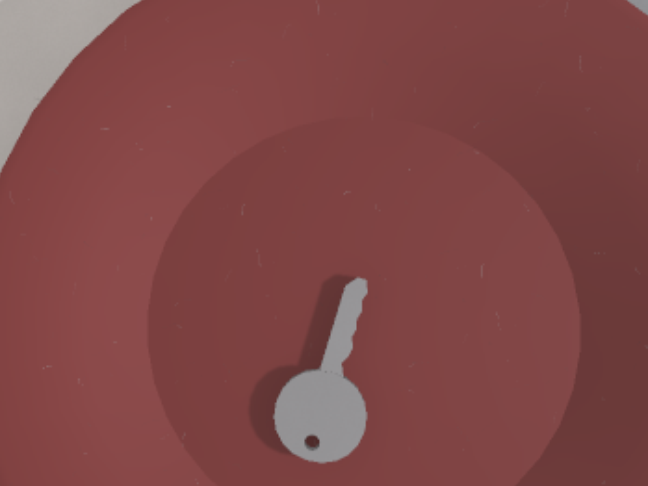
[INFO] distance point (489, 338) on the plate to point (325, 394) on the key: 4.4 centimetres.
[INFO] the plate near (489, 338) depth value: 17.4 centimetres.
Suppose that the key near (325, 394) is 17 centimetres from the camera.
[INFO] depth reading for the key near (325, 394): 17 centimetres.
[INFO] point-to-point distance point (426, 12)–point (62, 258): 10.9 centimetres.
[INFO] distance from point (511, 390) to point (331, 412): 4.6 centimetres.
